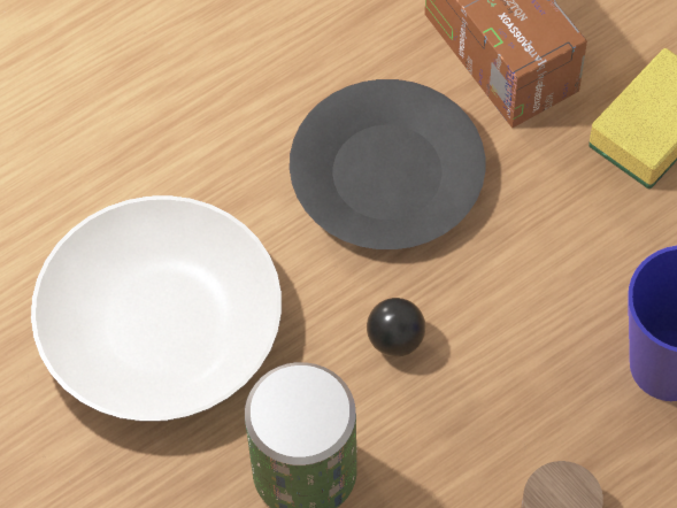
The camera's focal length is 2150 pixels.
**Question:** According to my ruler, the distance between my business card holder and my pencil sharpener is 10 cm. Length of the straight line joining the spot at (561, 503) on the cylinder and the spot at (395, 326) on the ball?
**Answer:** 17 cm.

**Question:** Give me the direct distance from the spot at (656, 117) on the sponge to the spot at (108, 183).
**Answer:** 42 cm.

